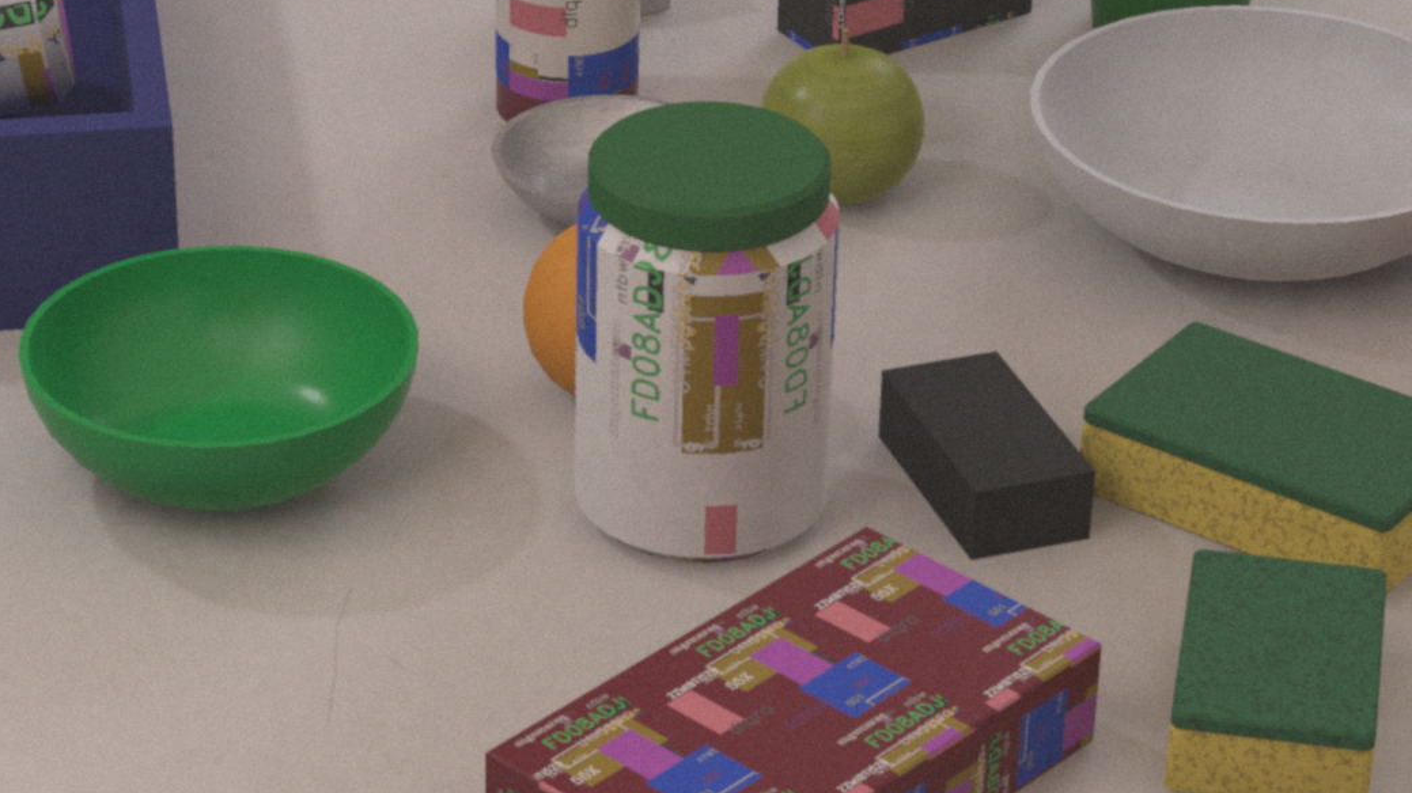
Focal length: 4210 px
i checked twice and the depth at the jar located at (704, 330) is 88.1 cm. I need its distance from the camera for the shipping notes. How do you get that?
Distance = 88.1 cm (given)
Answer: 88.1 cm
